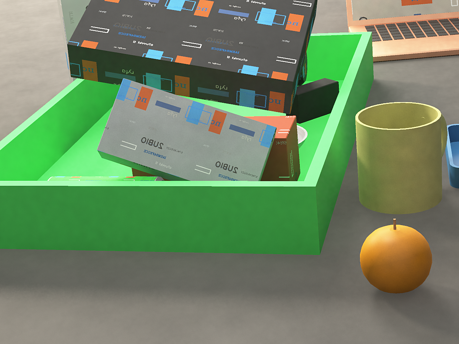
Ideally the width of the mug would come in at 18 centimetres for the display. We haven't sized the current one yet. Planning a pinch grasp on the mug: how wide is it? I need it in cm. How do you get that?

Distance ~ 107.5 cm
Edge pixels: (357, 160), (442, 156)
Apparent span = sqrt((442 - 357)**2 + (160 - 156)**2) = 85 px
Focal length ~ 990 px
Physical span = distance * apparent span / focal length = 107.5 * 85 / 990 = 9.2 cm
